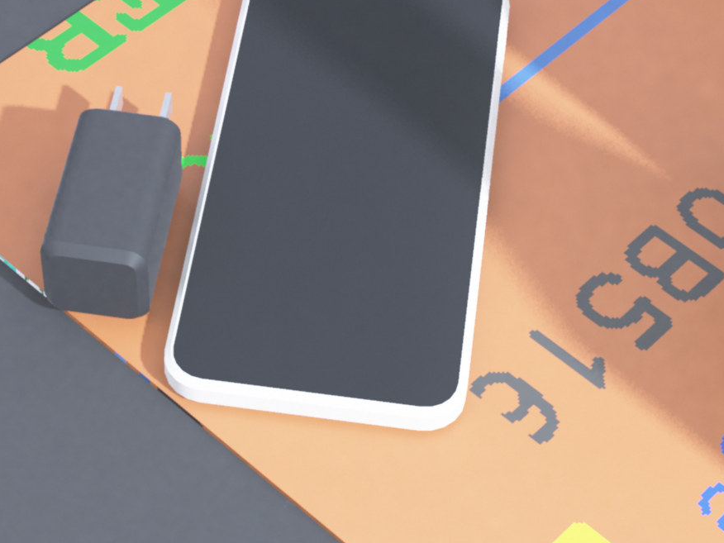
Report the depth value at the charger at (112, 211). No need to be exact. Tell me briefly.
Approximately 50 cm.
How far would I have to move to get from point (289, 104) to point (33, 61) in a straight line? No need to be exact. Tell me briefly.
I'd say 7 cm.
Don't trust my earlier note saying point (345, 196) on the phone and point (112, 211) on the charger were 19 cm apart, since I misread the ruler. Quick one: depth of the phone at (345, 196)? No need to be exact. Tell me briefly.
I'd estimate 53 cm.
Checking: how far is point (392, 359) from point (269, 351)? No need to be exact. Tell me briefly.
About 3 cm.
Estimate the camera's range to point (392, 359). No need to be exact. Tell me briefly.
50 cm or so.
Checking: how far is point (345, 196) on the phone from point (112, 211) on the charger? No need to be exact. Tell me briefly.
6 cm or so.
